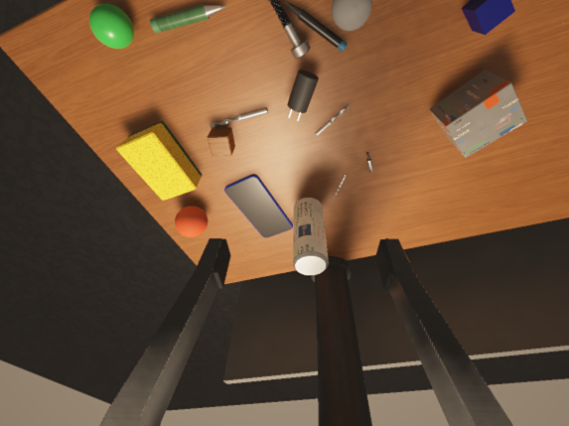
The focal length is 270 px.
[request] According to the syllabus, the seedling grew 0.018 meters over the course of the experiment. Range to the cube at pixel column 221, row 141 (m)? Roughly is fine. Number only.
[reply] 0.39
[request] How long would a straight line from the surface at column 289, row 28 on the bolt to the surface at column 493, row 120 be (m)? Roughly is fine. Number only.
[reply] 0.27
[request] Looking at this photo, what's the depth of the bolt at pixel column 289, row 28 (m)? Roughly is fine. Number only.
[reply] 0.31
